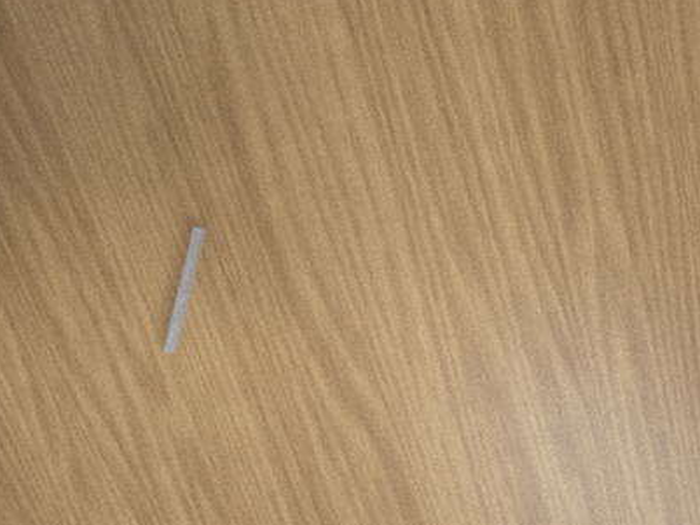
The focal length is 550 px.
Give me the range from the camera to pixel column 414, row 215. ~18 centimeters
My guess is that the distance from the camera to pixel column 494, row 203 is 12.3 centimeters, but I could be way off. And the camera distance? ~18 centimeters
